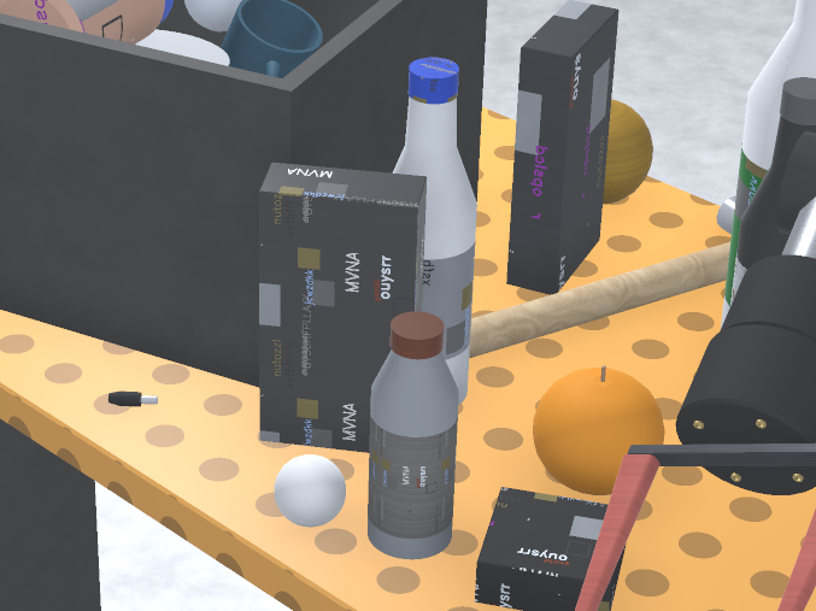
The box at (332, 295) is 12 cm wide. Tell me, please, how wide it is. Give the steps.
Actual span ≈ 12.0 cm (from the question)
There's nothing to calculate: the width is 12.0 cm.
